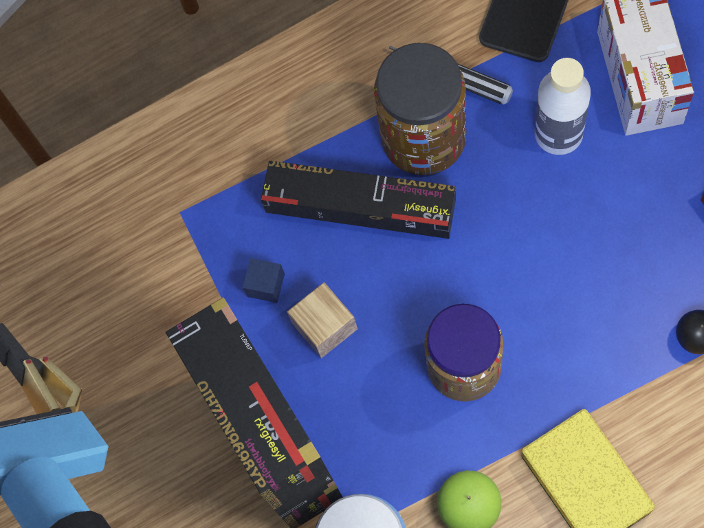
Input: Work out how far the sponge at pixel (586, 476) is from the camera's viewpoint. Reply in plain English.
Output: The camera is 1.34 meters from the sponge at pixel (586, 476).
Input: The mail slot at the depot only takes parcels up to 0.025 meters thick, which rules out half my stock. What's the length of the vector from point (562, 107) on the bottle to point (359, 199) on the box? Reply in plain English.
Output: About 0.22 meters, straight-line.
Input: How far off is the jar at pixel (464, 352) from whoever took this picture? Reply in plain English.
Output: That's 1.3 meters.
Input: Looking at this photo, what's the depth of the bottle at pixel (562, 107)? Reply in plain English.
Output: Estimated at 1.37 meters.
